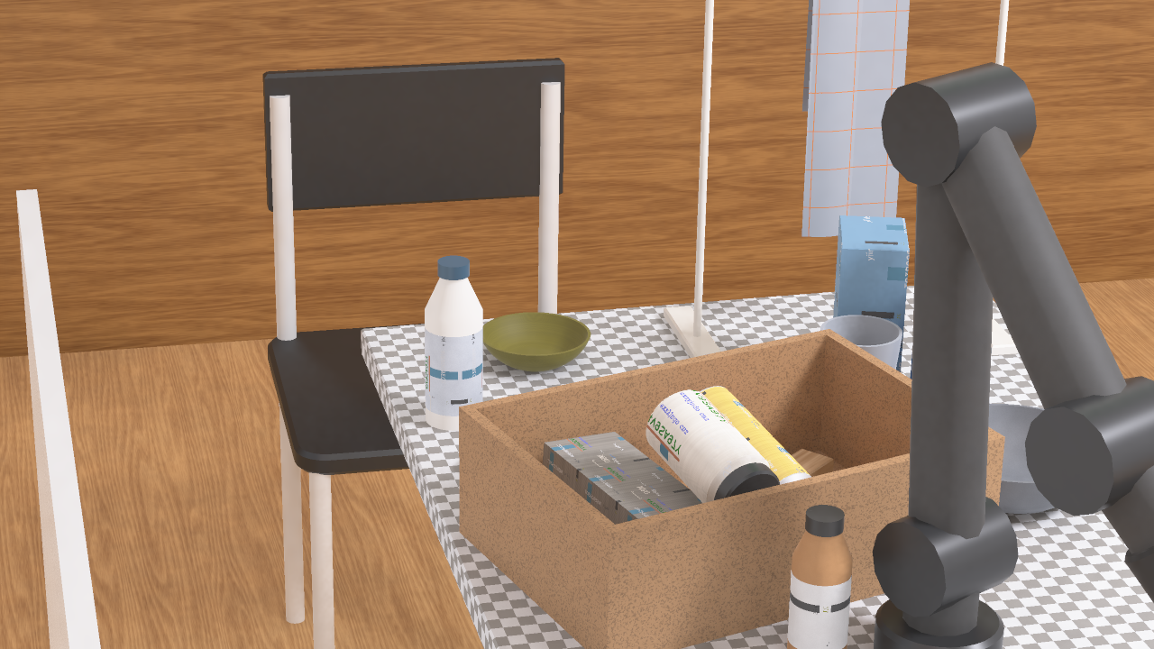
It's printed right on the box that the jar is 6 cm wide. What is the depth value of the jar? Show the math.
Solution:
Actual size = 6.0 cm (as stated)
Endpoints: (682, 479), (735, 429)
Apparent size = √((735 − 682)² + (479 − 429)²) = 73 px
Focal length ≈ 2510 px
Depth = focal length × actual size ÷ apparent size = 2510 × 6.0 ÷ 73 = 206.3 cm
